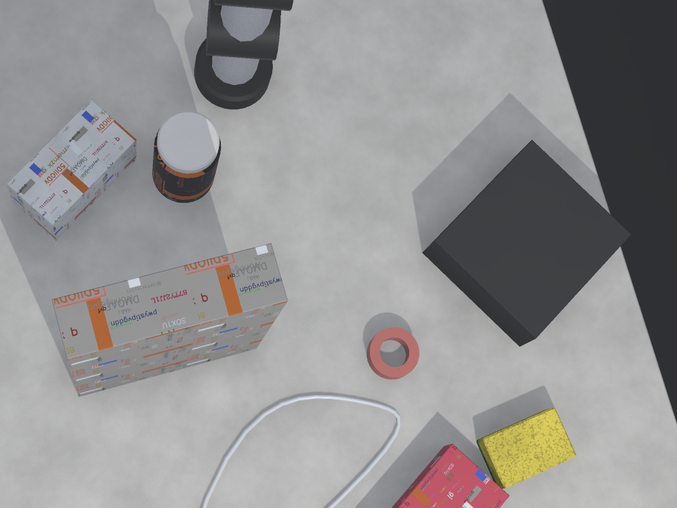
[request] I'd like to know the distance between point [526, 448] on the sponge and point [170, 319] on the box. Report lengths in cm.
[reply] 47.2 centimetres
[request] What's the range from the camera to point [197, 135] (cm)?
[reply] 133.6 centimetres
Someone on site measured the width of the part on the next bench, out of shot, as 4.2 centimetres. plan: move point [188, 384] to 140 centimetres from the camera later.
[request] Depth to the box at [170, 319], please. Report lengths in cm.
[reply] 112.9 centimetres
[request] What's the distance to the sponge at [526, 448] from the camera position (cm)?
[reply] 142 centimetres
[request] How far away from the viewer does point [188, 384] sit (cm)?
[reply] 140.9 centimetres
